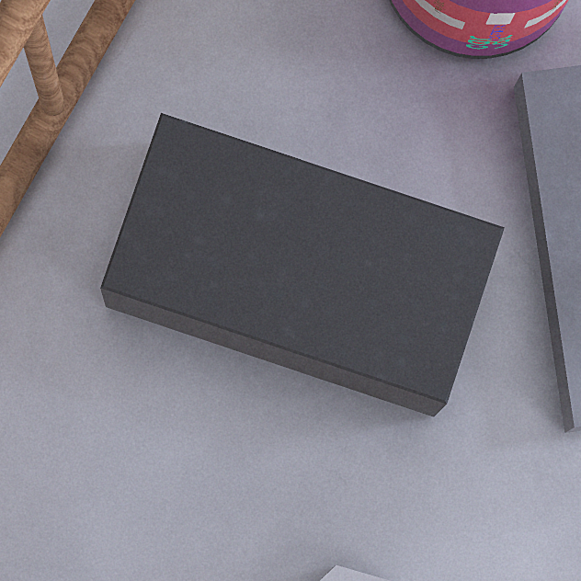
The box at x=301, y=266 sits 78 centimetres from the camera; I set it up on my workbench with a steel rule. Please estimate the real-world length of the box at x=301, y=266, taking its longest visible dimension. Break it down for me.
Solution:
Distance from the camera ≈ 78.0 cm (given)
Edges: (128, 208), (473, 323)
Apparent span = √((473 − 128)² + (323 − 208)²) = 364 px
Focal length ≈ 2680 px
Physical span = distance from the camera × apparent span / focal length = 78.0 × 364 / 2680 = 10.6 cm
